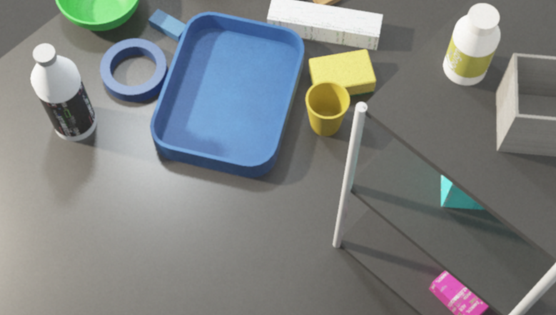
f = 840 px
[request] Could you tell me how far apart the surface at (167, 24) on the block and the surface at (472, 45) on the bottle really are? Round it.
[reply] 28 inches
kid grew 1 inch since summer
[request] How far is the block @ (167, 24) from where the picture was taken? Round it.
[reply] 55 inches
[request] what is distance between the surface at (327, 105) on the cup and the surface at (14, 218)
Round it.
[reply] 20 inches
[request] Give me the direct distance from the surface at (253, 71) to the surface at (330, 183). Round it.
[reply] 9 inches
